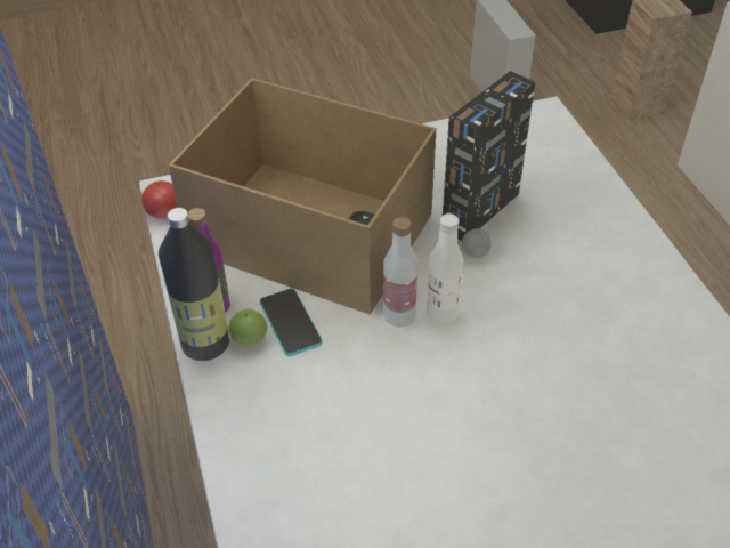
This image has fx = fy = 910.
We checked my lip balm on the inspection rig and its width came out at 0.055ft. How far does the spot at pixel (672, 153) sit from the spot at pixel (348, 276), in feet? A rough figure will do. 7ft
